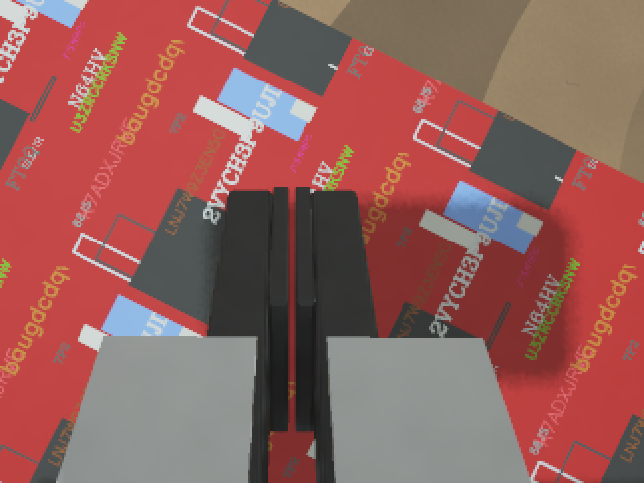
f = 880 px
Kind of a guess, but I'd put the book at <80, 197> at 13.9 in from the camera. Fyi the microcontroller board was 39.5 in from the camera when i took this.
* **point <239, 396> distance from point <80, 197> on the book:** 4.4 in.
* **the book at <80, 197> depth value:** 7.5 in.
